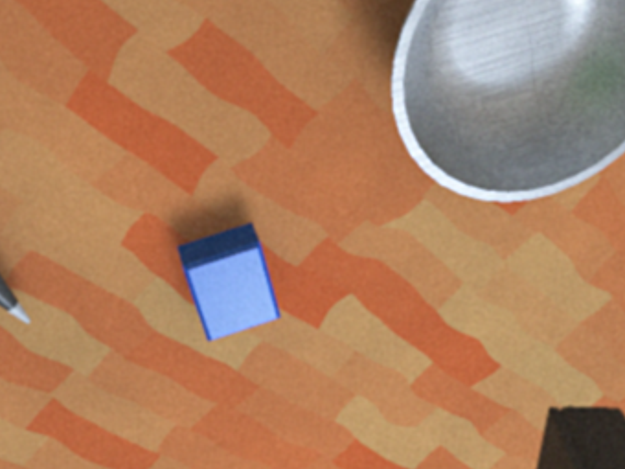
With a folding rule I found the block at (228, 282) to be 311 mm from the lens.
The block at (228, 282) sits 311 mm from the camera.
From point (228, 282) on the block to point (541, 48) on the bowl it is 125 mm.
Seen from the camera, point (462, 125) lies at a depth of 308 mm.
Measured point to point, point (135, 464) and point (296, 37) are 176 mm apart.
